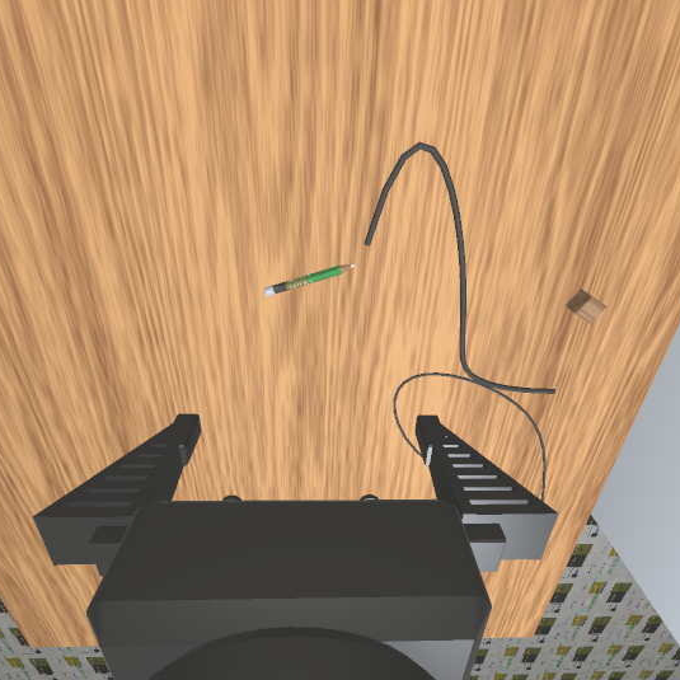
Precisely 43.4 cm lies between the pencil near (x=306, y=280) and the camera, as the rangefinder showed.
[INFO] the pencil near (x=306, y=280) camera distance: 43.4 cm
